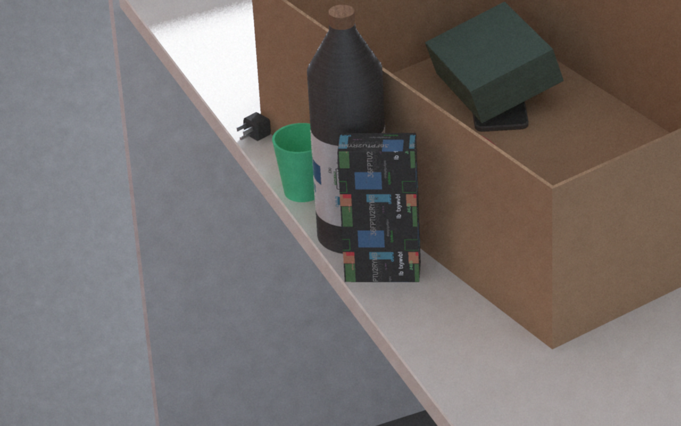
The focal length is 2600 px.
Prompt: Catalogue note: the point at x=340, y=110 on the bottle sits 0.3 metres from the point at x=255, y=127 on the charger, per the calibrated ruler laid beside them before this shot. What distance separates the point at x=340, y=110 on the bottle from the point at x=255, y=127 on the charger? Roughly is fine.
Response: 0.3 metres.

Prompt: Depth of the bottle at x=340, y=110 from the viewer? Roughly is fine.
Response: 2.7 metres.

